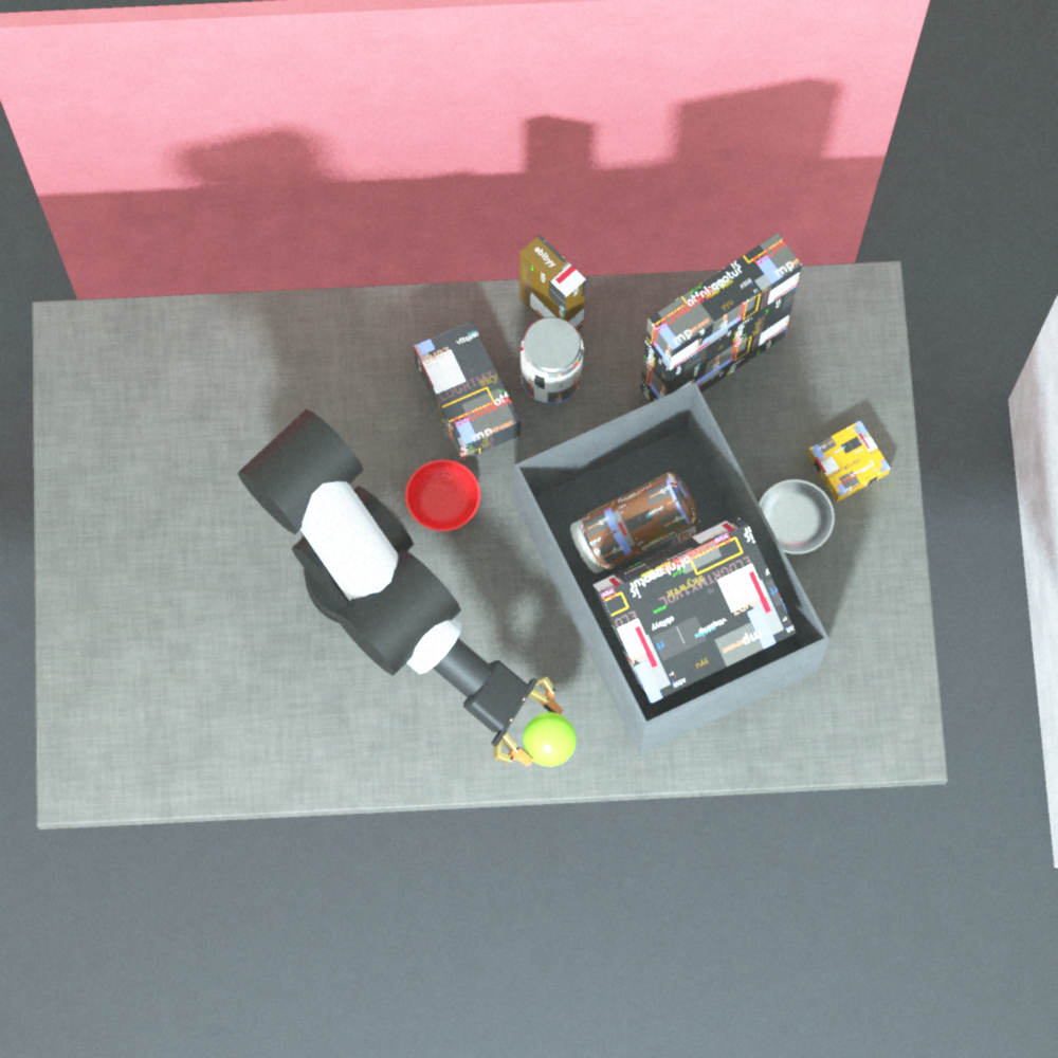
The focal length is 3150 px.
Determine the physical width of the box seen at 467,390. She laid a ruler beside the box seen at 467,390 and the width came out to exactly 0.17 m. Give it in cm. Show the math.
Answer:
Physical span = 17.0 cm, as given
There's nothing to calculate: the width is 17.0 cm.
